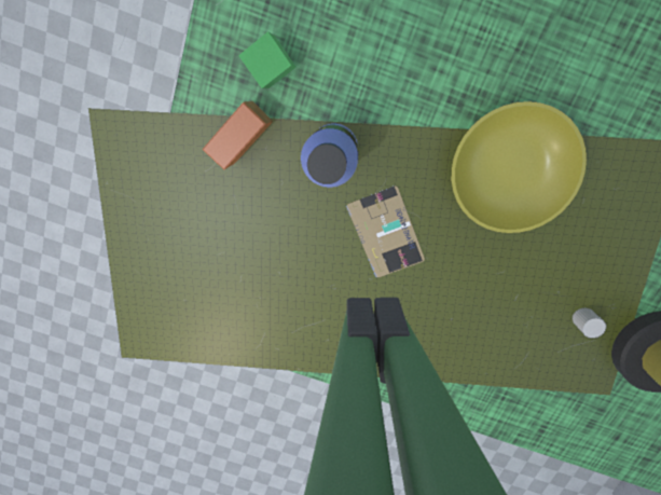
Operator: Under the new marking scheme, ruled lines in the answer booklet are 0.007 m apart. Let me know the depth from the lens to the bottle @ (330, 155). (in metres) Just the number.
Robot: 0.324
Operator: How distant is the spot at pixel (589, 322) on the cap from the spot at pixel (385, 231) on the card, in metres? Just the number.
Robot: 0.226
